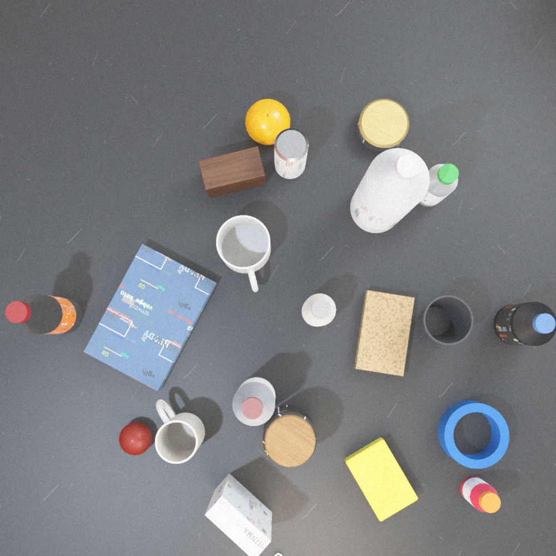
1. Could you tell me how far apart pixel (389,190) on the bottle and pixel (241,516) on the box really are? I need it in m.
0.507 m
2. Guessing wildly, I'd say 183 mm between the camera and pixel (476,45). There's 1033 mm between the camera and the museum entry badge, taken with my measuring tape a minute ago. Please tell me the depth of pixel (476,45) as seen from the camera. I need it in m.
1.269 m
